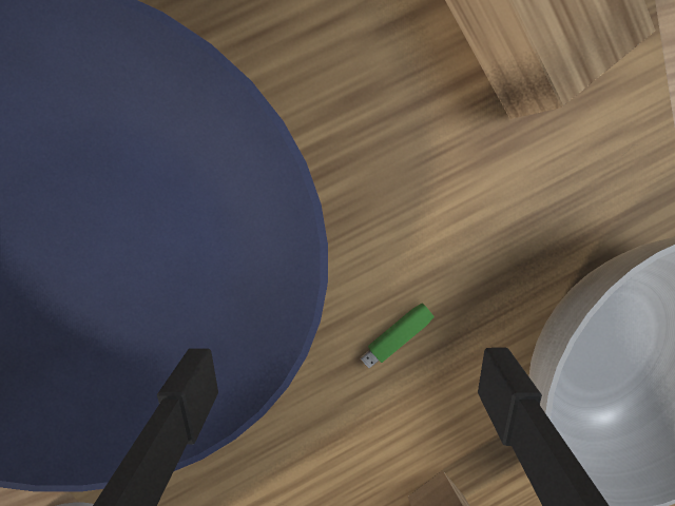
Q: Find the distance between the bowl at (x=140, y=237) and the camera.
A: About 0.145 metres.
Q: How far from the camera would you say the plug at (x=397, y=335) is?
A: About 0.175 metres.
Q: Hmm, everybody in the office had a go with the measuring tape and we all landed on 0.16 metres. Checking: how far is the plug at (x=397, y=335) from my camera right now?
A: 0.16 metres.
